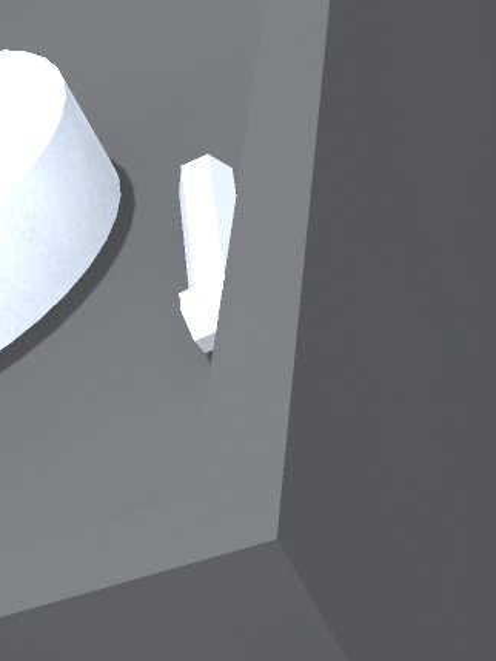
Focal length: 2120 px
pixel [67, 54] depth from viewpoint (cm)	38.4
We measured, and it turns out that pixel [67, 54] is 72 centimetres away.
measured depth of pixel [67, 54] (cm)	72
